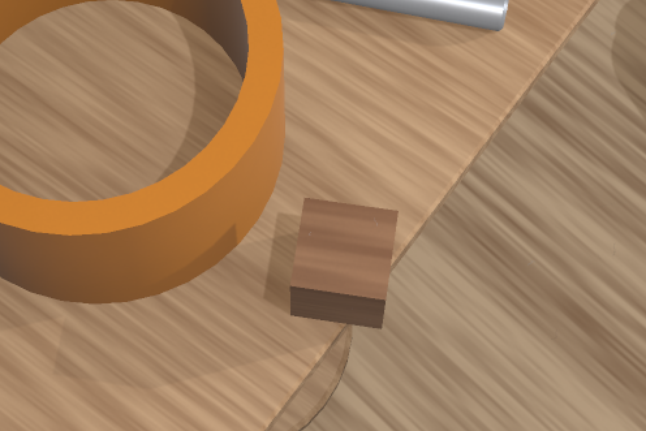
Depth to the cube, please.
40.4 cm.

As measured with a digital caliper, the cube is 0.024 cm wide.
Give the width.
Roughly 2.2 cm. The 0.024 cm figure must have the wrong number or unit.

